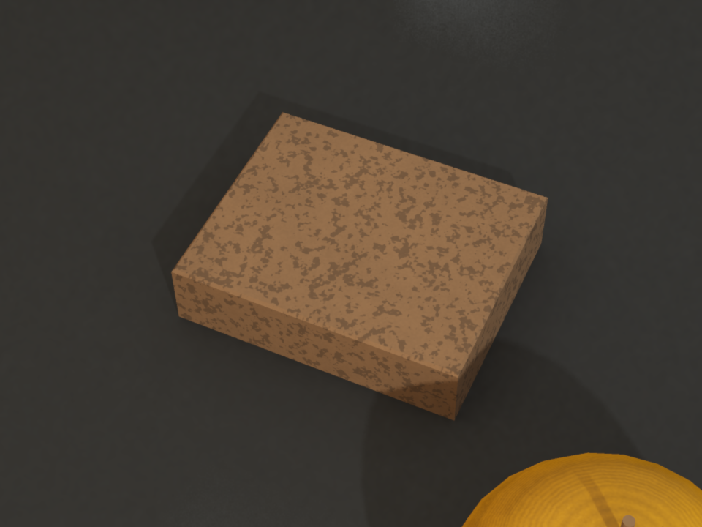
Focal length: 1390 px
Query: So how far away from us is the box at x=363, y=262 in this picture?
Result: 15.1 inches
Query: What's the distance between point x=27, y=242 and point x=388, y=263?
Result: 4.5 inches
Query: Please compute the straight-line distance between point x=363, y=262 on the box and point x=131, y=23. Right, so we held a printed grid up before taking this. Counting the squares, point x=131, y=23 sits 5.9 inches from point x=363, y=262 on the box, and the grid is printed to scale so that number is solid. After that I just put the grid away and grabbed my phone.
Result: 5.9 inches
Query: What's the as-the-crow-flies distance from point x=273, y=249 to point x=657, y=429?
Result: 4.5 inches
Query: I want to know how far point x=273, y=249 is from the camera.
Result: 15.2 inches
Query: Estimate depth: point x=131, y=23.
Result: 18.8 inches
